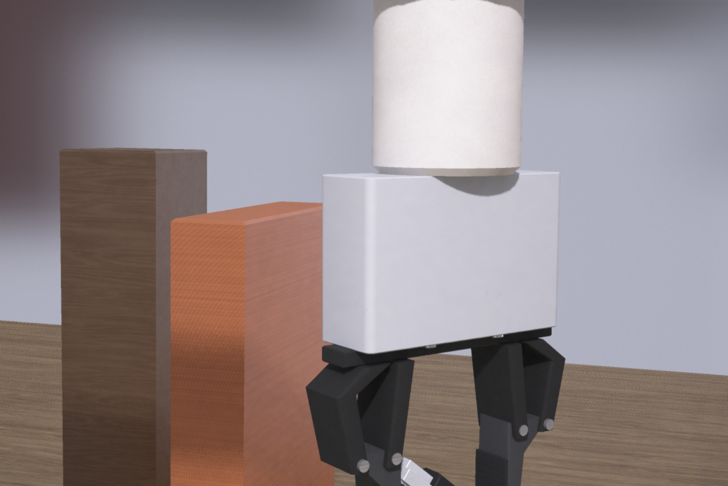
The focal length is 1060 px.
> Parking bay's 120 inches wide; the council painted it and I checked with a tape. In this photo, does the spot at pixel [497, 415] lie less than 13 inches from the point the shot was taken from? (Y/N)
N
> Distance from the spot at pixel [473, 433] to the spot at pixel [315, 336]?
78 inches
